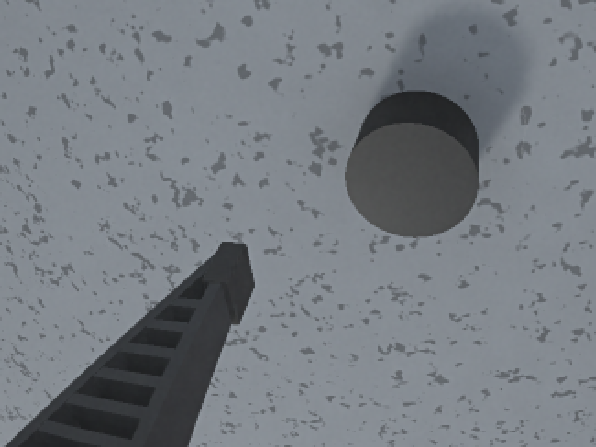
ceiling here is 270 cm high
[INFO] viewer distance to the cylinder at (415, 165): 16 cm.
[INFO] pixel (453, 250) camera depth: 20 cm.
